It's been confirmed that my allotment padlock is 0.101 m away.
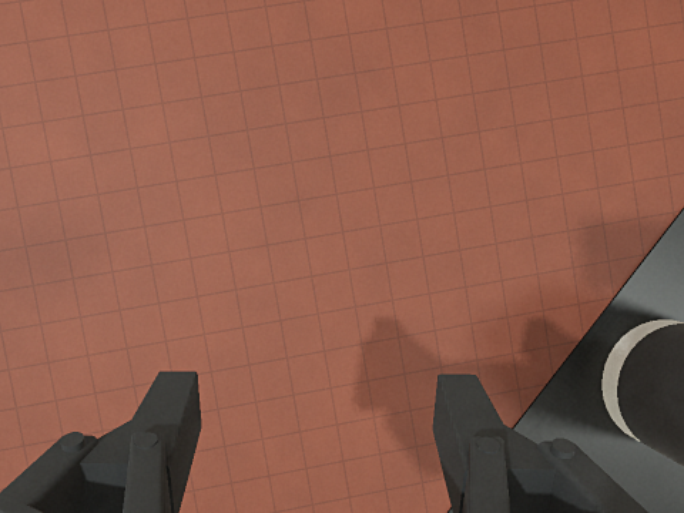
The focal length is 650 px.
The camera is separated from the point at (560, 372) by 0.358 m.
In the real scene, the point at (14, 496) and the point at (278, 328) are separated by 0.225 m, point to point.
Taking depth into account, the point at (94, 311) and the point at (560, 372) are 0.25 m apart.
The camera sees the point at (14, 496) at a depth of 0.116 m.
